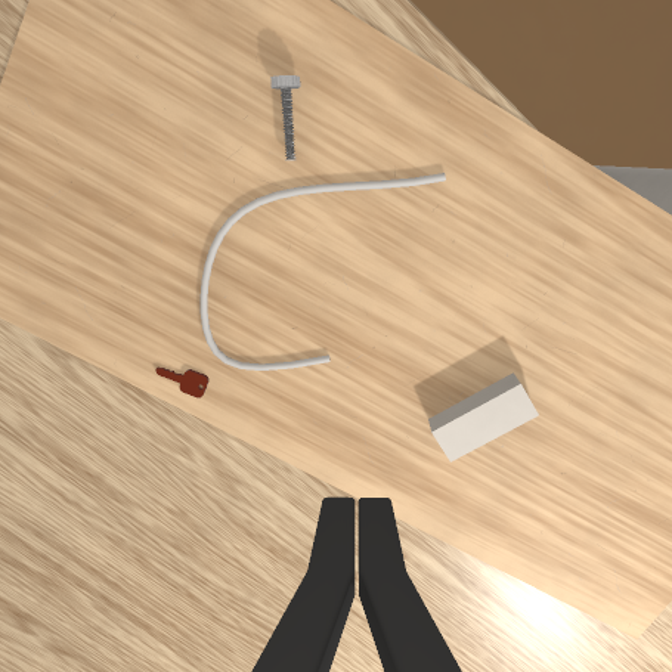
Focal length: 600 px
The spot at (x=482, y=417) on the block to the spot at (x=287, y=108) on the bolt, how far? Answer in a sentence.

The direct distance between the spot at (x=482, y=417) on the block and the spot at (x=287, y=108) on the bolt works out to 259 millimeters.

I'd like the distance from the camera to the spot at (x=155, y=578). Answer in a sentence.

Seen from the camera, the spot at (x=155, y=578) lies at a depth of 534 millimeters.

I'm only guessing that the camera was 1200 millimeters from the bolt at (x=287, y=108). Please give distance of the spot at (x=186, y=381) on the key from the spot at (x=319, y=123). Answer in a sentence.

Taking depth into account, the spot at (x=186, y=381) on the key and the spot at (x=319, y=123) are 217 millimeters apart.

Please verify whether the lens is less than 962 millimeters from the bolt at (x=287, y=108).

yes

